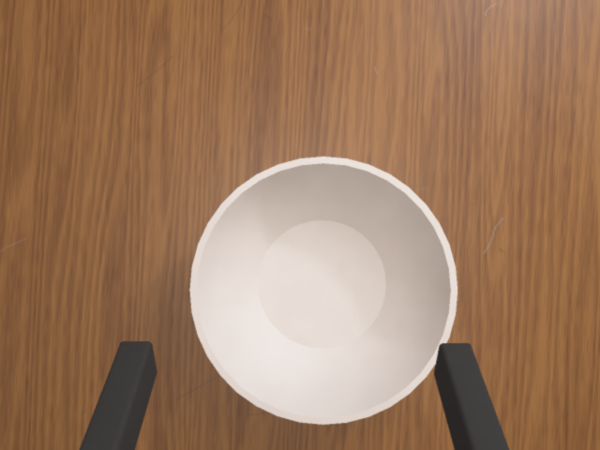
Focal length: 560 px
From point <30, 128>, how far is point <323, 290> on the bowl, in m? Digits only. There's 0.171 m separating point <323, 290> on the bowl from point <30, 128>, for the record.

0.171

